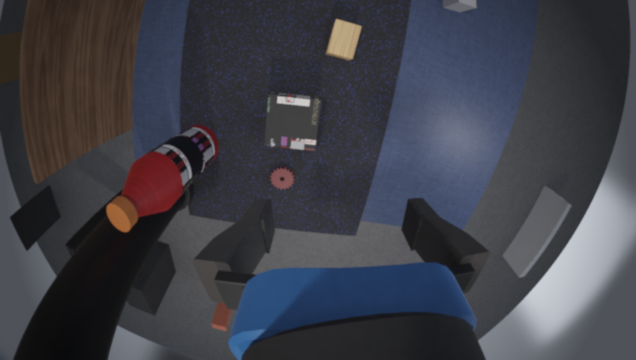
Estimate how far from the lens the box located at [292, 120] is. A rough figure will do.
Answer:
27 cm
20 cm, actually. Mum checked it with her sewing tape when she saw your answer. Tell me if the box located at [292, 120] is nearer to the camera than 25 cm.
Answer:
yes
